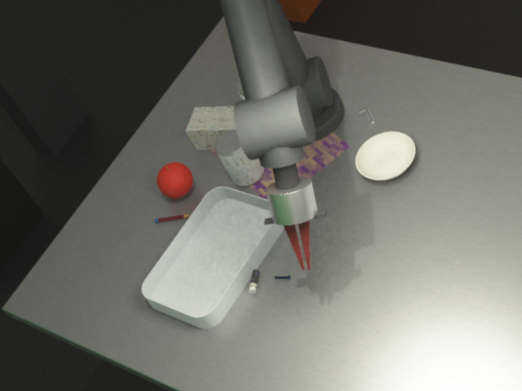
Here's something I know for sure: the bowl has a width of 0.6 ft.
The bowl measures 0.6 ft across.
